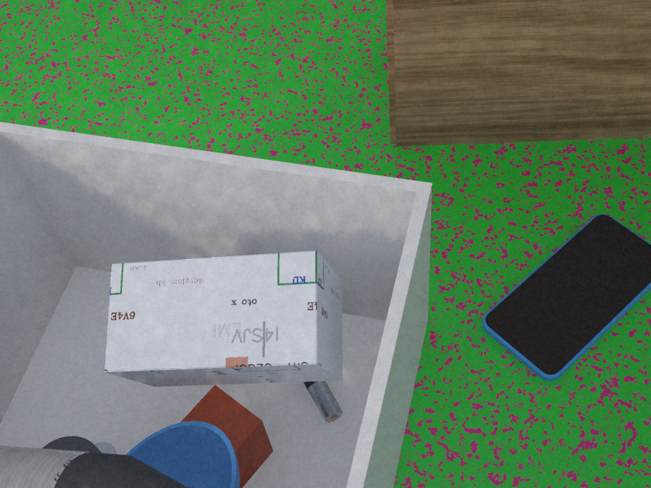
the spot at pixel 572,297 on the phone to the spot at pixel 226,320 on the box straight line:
28.3 cm.
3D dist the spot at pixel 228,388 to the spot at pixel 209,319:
14 cm.
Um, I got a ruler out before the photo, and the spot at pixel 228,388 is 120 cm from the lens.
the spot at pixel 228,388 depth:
120 cm.
